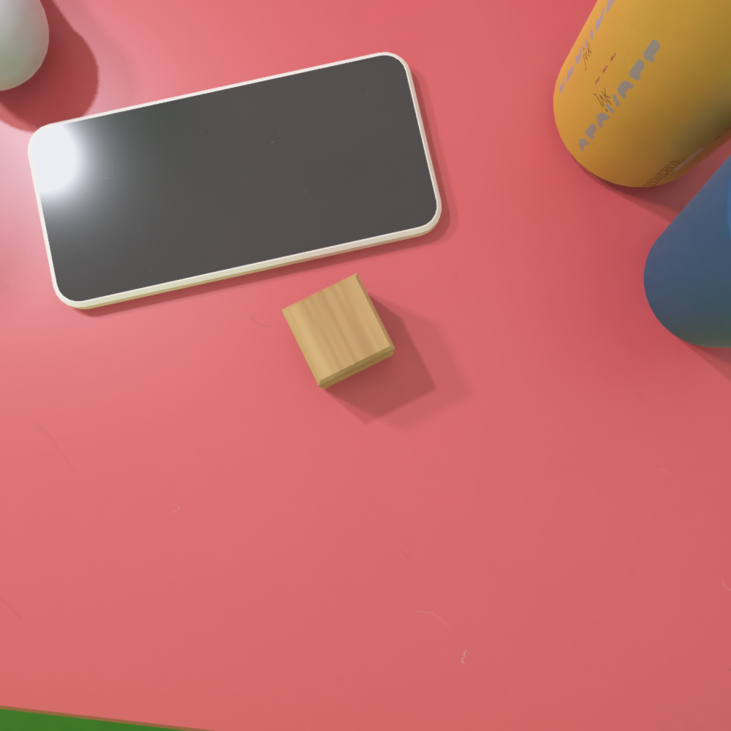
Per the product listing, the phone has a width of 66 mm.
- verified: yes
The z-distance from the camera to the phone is 270 mm.
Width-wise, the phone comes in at 66 mm.
